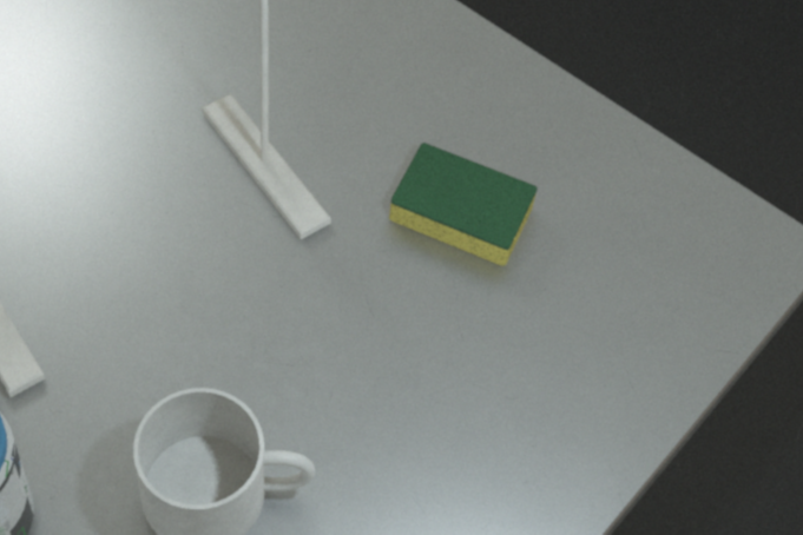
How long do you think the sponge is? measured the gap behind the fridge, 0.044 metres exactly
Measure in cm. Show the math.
Depth ≈ 121.1 cm
Edge pixels: (403, 179), (523, 227)
Size in pixels = √((523 − 403)² + (227 − 179)²) = 129 px
Focal length ≈ 1460 px
Actual size = depth × size in pixels / focal length = 121.1 × 129 / 1460 = 10.7 cm
